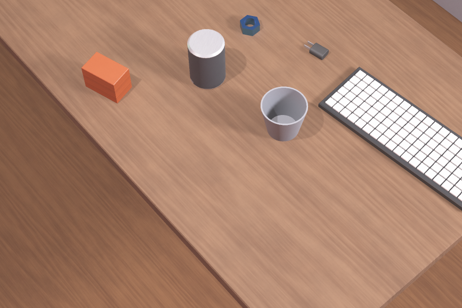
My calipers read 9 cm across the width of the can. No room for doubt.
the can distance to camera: 220 cm
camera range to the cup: 225 cm
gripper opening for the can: 9 cm
